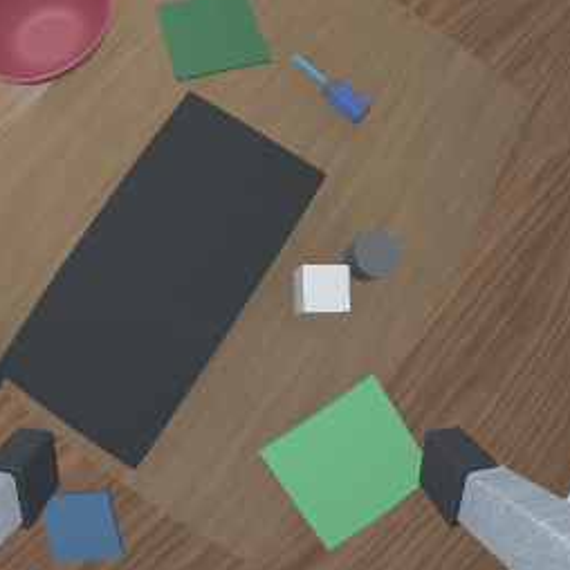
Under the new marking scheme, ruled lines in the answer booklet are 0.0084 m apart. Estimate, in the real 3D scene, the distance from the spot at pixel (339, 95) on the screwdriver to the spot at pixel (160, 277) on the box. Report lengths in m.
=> 0.21
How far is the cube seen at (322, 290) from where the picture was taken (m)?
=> 0.35
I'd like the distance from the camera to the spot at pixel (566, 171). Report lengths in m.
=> 0.44
